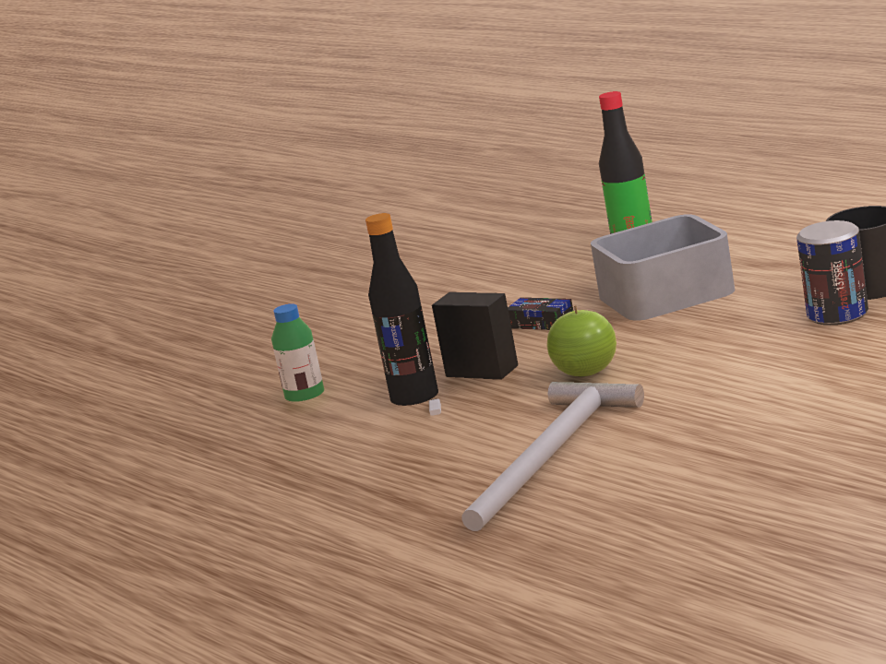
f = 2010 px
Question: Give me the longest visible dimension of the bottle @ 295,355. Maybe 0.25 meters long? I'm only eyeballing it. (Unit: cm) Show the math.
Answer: Depth ≈ 248.9 cm
Opposite edges: (284, 304), (305, 400)
Apparent size = √((305 - 284)² + (400 - 304)²) = 98 px
Actual size = depth × apparent size / focal length = 248.9 × 98 / 2010 = 12.1 cm
